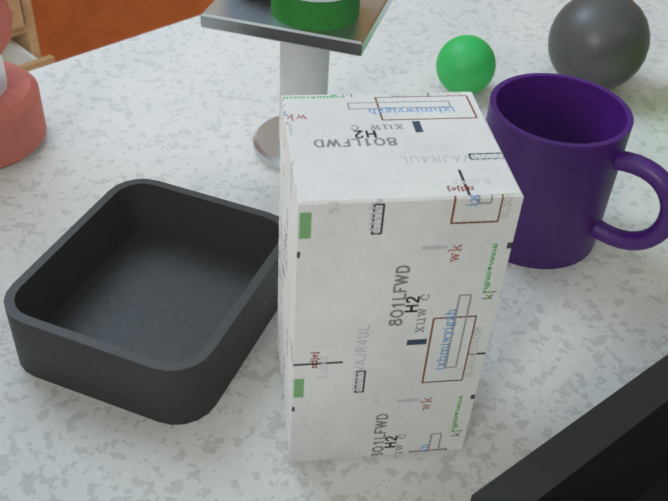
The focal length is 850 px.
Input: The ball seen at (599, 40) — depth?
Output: 54.8 cm.
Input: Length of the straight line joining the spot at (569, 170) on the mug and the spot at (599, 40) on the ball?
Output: 18.2 cm.
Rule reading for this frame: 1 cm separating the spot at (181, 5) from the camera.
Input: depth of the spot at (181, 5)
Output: 1 cm can't be right. It looks like about 242.2 cm.
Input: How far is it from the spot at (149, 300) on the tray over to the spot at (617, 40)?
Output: 34.3 cm.
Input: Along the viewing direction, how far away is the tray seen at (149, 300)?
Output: 40.9 cm.
